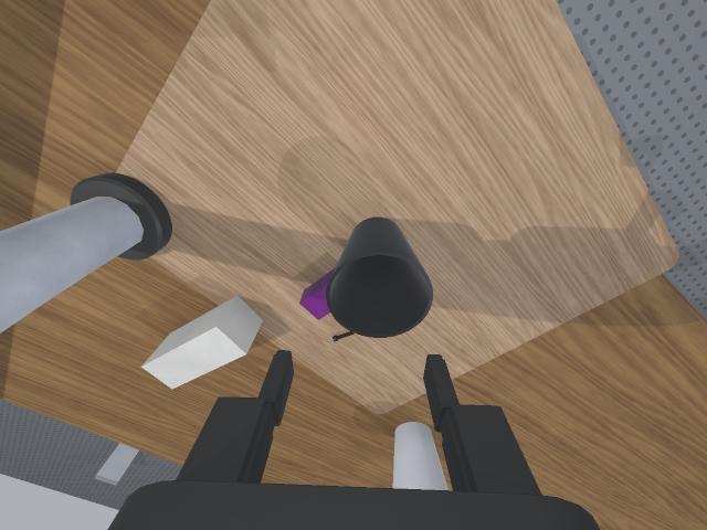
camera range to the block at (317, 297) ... 31.1 cm
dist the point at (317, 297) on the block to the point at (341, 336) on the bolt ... 8.4 cm
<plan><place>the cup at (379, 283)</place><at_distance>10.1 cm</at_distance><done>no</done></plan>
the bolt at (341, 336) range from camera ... 36.8 cm
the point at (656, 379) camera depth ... 38.7 cm
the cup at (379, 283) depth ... 28.8 cm
